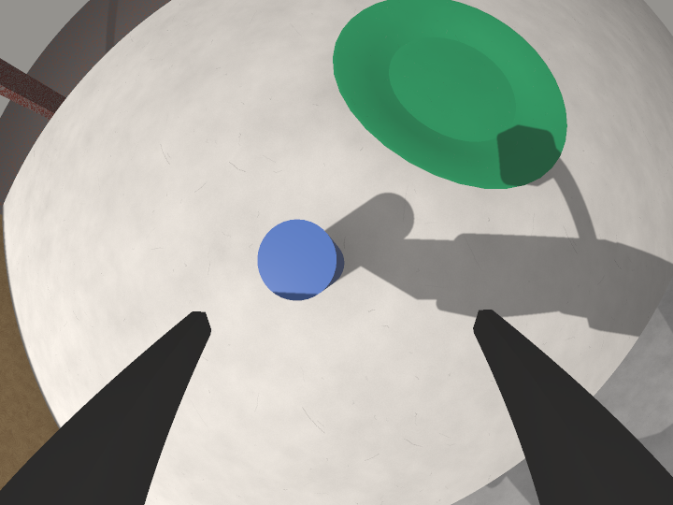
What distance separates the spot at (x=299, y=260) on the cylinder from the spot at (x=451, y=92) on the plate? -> Somewhere around 6.8 in.
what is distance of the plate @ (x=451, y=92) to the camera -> About 6.6 in.
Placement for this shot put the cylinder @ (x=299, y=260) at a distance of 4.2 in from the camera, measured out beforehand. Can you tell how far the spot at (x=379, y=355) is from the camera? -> That's 6.9 in.
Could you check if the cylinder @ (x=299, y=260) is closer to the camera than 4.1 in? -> nope
